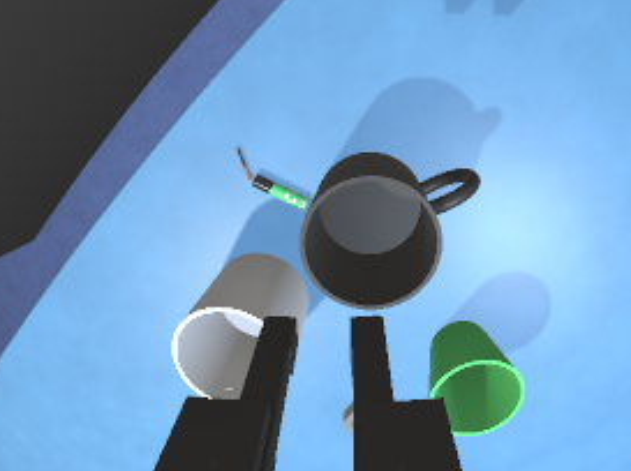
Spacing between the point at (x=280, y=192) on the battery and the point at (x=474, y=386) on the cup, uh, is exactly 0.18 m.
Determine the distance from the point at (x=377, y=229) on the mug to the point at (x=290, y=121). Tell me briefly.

I get 0.085 m.

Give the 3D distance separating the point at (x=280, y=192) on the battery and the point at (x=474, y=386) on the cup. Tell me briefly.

It comes to 0.18 m.

